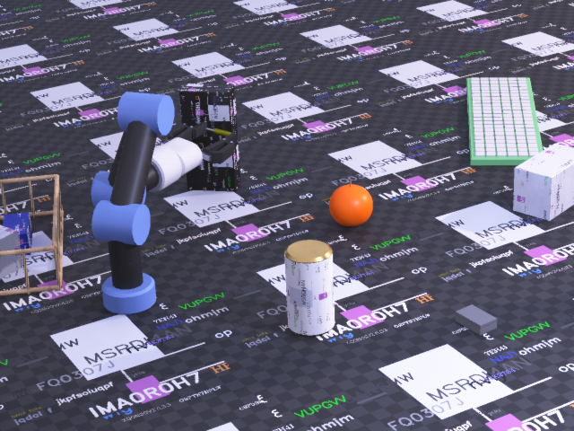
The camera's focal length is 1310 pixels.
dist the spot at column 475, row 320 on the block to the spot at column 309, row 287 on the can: 0.24m
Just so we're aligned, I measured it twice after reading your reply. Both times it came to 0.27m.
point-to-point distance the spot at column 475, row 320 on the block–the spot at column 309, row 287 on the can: 0.27m
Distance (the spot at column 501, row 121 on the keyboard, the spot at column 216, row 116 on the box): 0.67m
